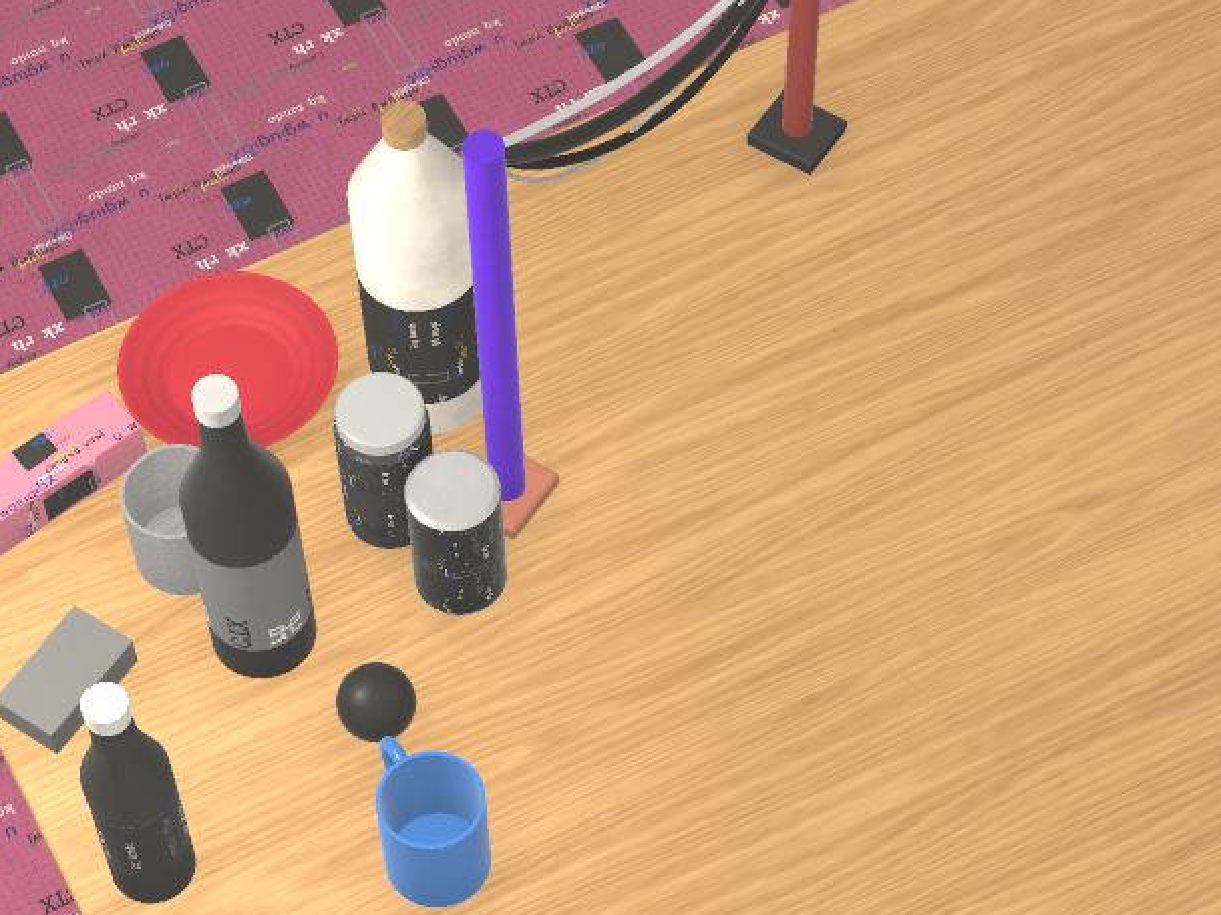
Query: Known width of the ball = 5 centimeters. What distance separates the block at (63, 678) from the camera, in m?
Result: around 2.13m
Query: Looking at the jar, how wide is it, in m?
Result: around 0.06m
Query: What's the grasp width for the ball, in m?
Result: 0.05m
